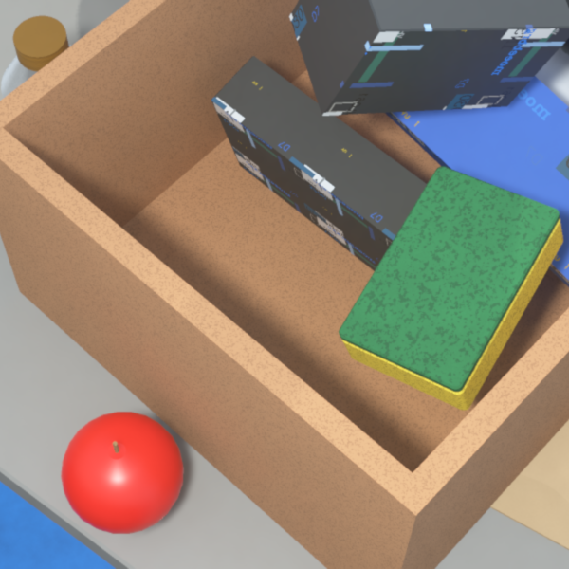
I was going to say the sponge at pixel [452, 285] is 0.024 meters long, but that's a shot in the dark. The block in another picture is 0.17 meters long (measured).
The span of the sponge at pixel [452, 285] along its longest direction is 0.114 meters.
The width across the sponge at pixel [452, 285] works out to 0.076 meters.
